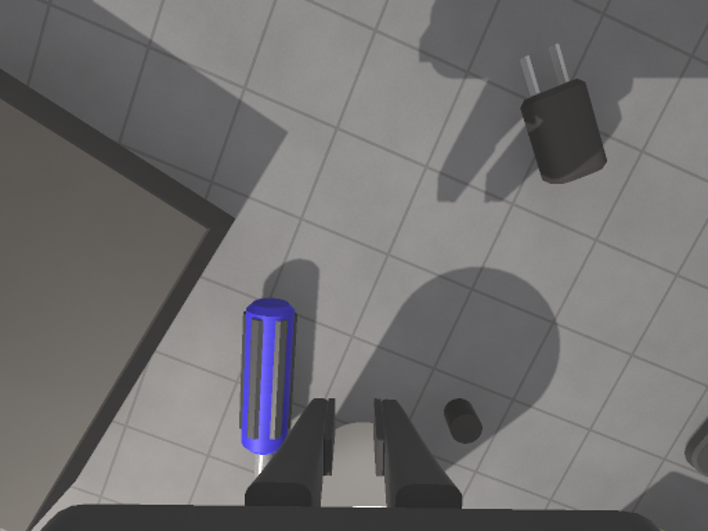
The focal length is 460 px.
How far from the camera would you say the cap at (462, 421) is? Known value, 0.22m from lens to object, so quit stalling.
The camera is separated from the cap at (462, 421) by 0.22m.
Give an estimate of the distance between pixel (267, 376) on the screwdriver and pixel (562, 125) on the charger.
A string stretched from pixel (267, 376) on the screwdriver to pixel (562, 125) on the charger would measure 0.166m.
